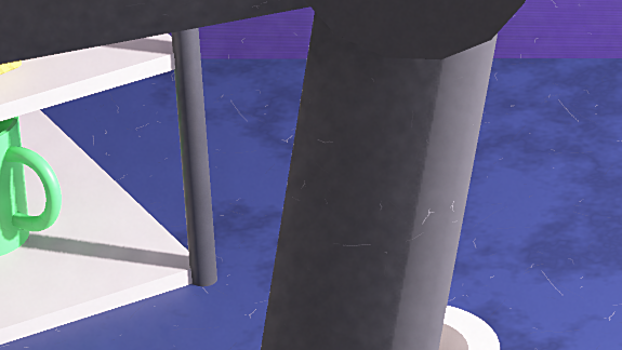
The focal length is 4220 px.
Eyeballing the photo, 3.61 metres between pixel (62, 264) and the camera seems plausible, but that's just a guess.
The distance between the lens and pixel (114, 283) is 2.63 metres.
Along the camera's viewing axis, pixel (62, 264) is 2.66 metres out.
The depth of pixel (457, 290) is 2.62 metres.
